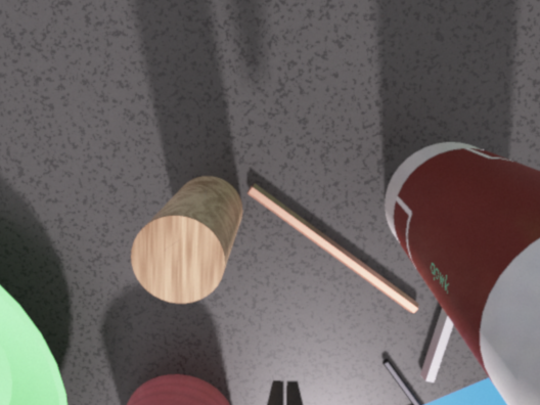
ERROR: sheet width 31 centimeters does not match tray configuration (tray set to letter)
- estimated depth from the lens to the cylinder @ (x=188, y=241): 12.5 centimeters.
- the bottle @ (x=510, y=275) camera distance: 8.1 centimeters.
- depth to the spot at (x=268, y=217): 17.5 centimeters.
